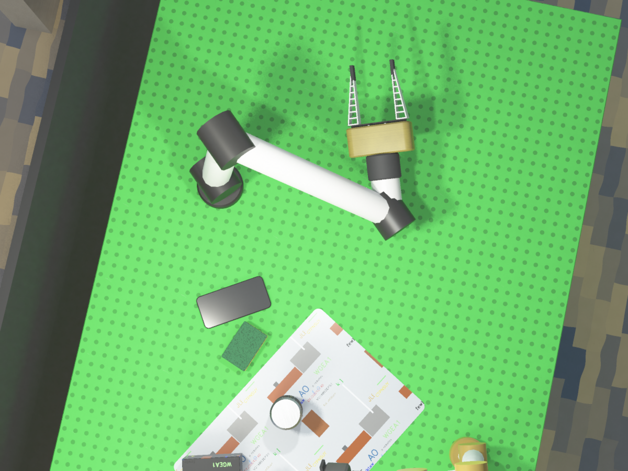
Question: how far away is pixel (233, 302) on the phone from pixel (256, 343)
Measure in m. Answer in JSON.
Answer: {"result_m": 0.11}

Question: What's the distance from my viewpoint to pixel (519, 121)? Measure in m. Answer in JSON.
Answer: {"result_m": 2.44}

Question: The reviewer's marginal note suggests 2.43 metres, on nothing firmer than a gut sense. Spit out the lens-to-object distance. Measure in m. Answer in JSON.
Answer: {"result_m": 2.44}

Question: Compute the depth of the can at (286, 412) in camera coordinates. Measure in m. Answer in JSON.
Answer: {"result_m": 2.25}

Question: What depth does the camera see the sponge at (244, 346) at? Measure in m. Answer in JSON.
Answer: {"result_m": 2.35}

